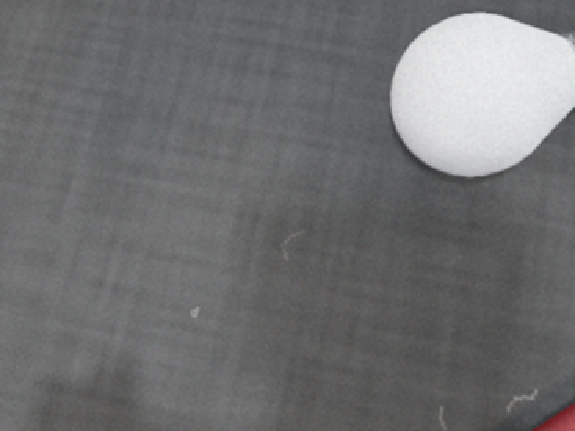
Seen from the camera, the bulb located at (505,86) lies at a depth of 147mm.
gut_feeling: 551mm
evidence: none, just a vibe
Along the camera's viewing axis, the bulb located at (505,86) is 147mm out.
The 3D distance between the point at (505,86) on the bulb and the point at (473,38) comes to 12mm.
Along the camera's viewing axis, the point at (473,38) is 150mm out.
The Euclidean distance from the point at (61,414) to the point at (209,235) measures 55mm.
